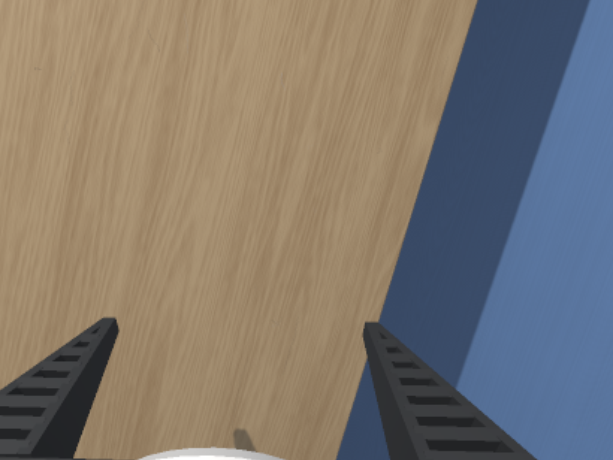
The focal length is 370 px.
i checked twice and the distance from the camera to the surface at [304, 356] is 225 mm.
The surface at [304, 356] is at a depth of 225 mm.
